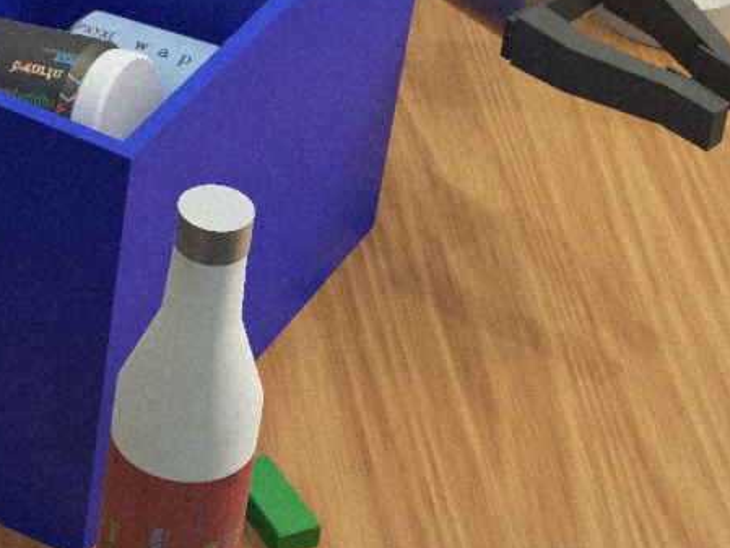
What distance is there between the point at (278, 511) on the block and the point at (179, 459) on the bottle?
0.16 m.
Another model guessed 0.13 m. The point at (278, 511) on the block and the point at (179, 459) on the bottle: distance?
0.16 m.
